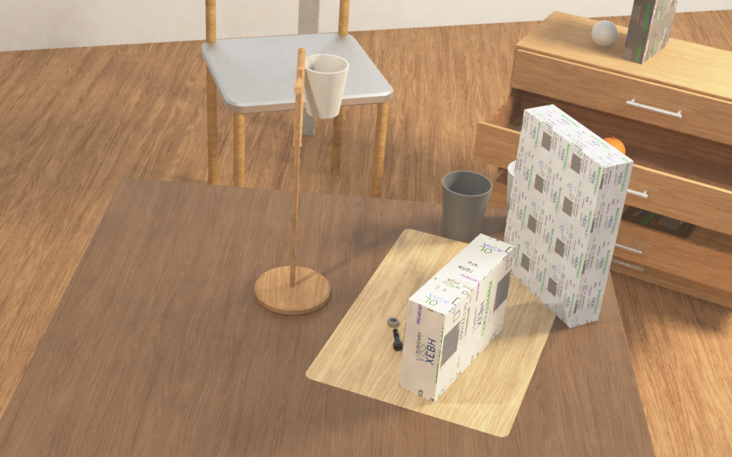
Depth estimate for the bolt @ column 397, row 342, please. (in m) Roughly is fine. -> approx. 1.6 meters
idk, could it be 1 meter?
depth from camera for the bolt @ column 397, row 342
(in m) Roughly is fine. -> approx. 1.6 meters
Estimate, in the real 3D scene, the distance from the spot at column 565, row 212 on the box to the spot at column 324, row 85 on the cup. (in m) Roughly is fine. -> approx. 0.4 meters
